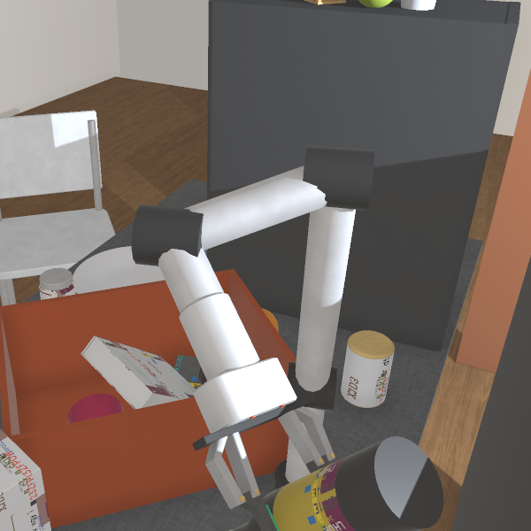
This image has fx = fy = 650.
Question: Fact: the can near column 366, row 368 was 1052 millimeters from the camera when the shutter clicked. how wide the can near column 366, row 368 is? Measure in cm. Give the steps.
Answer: Depth = 105.2 cm (as stated)
Endpoints: (344, 365), (390, 373)
Size in the image = sqrt((390 - 344)^2 + (373 - 365)^2) = 47 px
True size = depth * size in the image / focal length = 105.2 * 47 / 650 = 7.6 cm
